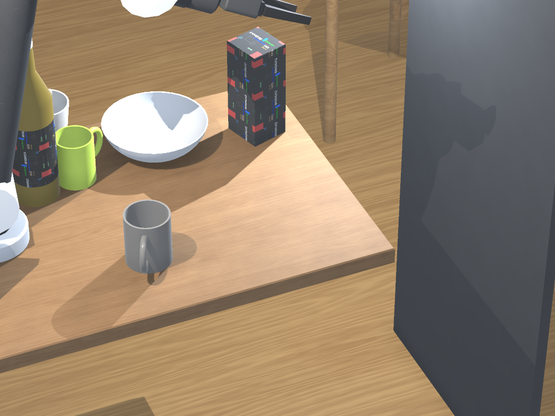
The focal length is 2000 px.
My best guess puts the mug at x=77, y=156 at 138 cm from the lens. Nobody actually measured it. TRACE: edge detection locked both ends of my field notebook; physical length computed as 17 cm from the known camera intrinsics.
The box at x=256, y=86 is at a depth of 327 cm.
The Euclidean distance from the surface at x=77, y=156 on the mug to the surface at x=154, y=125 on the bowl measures 21 cm.
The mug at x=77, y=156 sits 321 cm from the camera.
